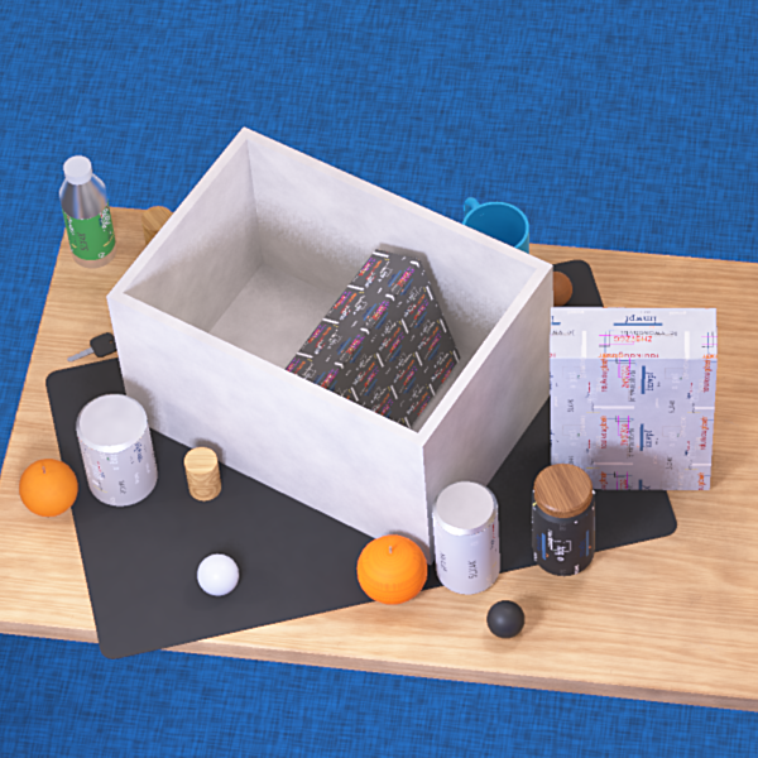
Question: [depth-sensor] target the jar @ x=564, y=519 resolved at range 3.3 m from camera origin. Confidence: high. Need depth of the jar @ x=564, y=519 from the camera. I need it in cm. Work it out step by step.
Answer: Distance ≈ 330.0 cm (your figure)
Answer: 330.0 cm
